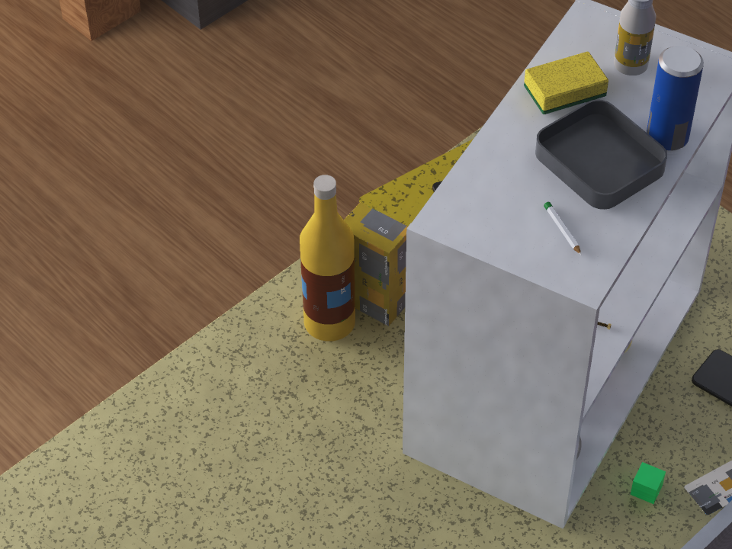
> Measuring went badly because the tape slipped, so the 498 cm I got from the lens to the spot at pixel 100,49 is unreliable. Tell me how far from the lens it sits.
Looks like 393 cm.
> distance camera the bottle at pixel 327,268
Depth: 245 cm.
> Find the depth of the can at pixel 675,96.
Maybe 209 cm.
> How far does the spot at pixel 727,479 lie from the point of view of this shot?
It's 242 cm away.
